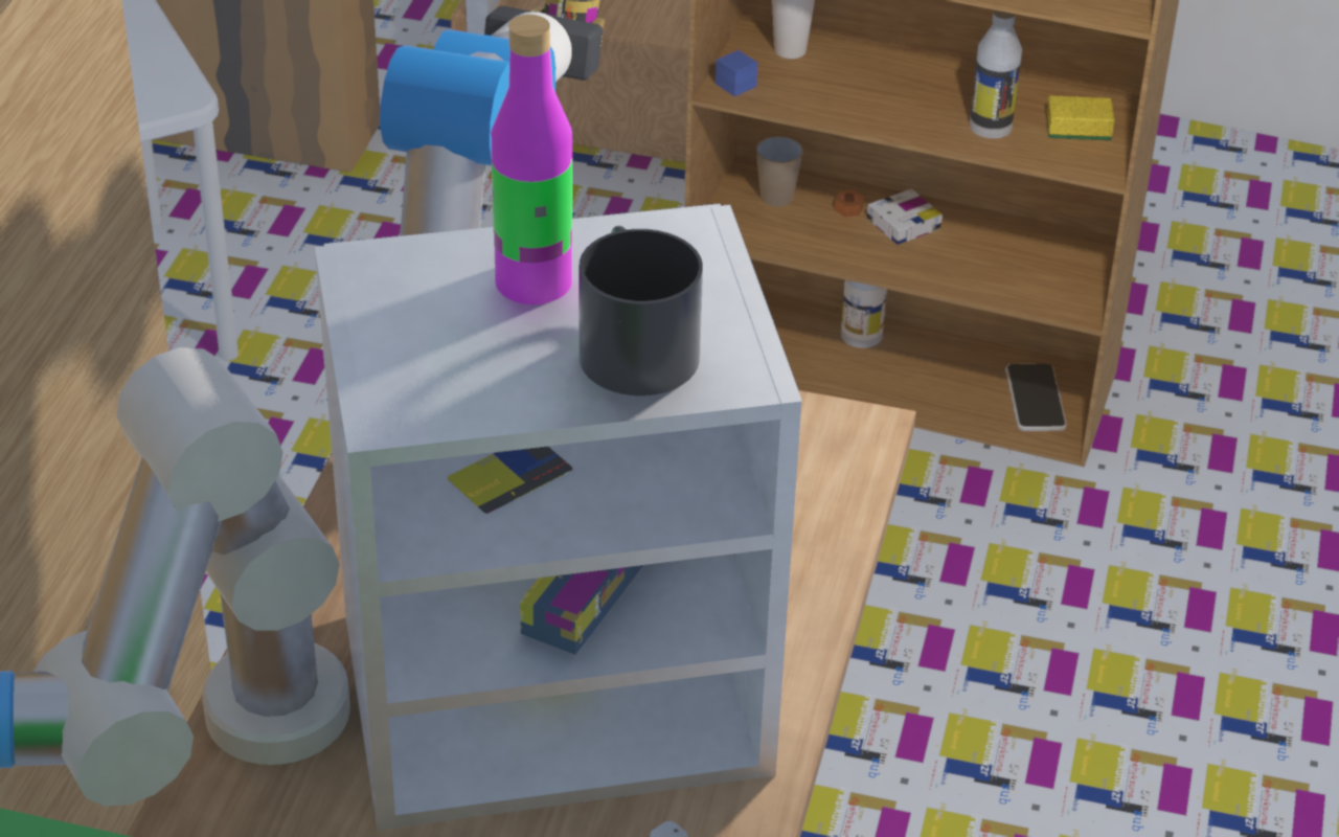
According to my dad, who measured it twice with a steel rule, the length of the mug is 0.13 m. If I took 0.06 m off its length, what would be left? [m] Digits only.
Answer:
0.07
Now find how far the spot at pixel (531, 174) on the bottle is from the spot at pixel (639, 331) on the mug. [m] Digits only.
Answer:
0.15
